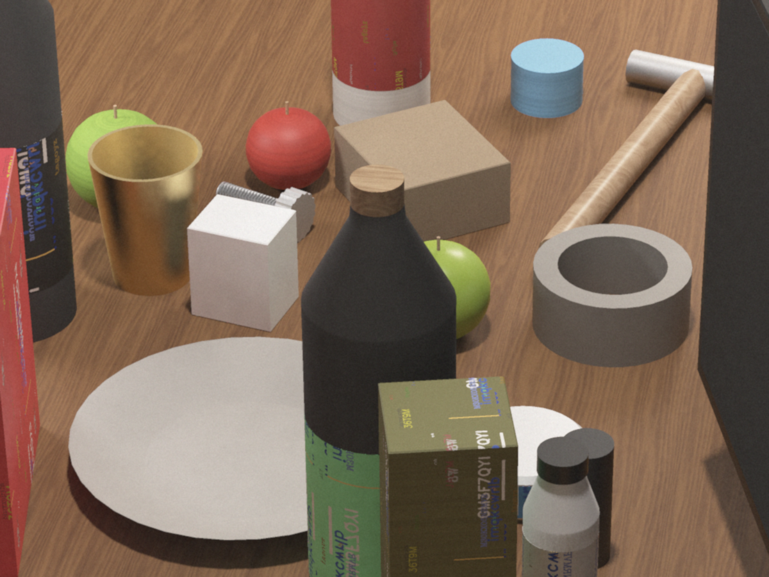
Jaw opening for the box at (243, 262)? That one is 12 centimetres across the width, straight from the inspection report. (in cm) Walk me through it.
True span = 12.0 cm (given)
There's nothing to calculate: the width is 12.0 cm.
